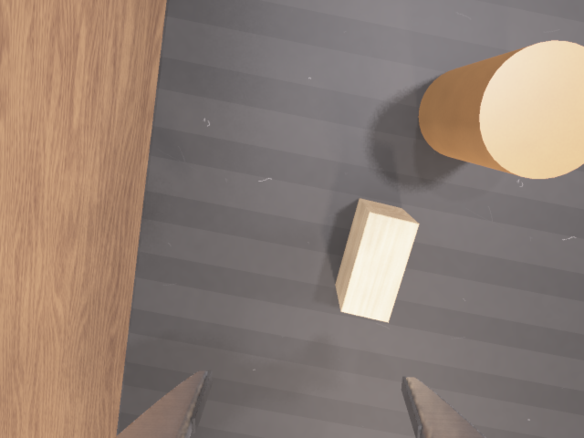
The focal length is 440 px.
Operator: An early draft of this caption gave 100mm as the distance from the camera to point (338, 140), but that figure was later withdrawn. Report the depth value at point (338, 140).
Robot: 250mm
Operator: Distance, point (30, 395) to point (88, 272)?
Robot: 365mm
